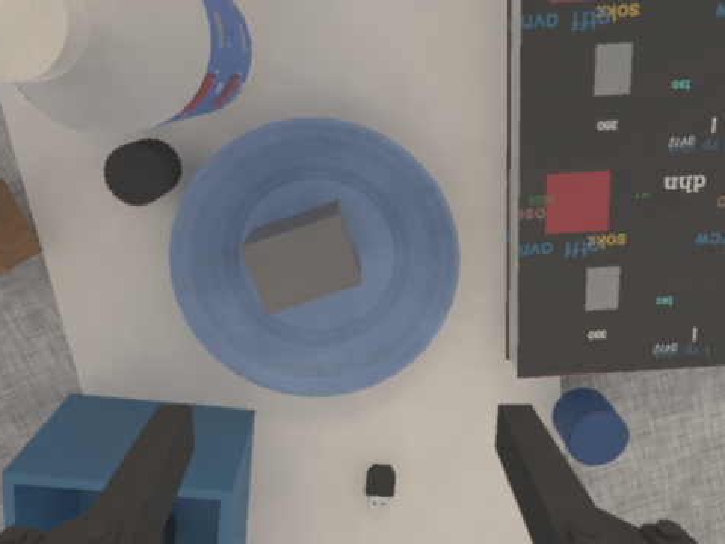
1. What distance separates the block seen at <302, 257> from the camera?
Around 32.9 centimeters.
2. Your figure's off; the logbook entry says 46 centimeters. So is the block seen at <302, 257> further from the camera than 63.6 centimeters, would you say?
No
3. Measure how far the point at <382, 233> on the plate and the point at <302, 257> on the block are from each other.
I get 8.2 centimeters.
